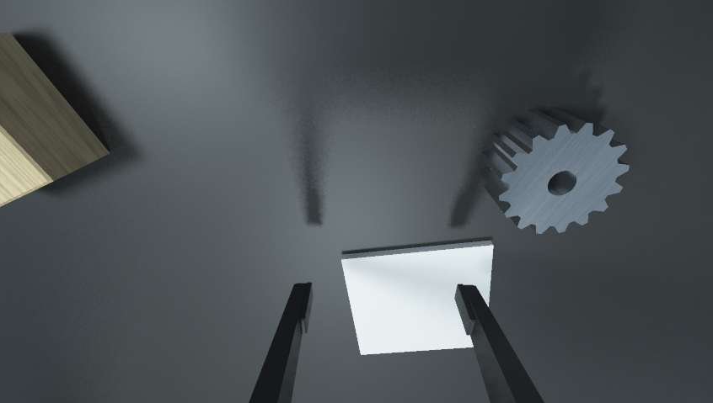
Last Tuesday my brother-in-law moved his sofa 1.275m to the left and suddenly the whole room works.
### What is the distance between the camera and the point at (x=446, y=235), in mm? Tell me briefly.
Looks like 154 mm.

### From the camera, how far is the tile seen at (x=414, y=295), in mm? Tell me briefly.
168 mm from the camera.

